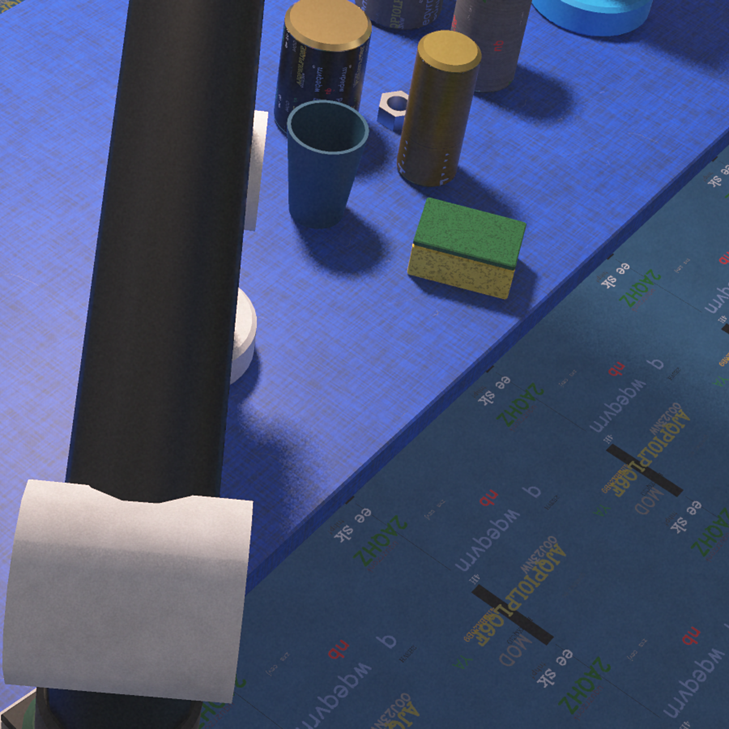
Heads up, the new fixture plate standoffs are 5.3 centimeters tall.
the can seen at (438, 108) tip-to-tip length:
14 centimeters.
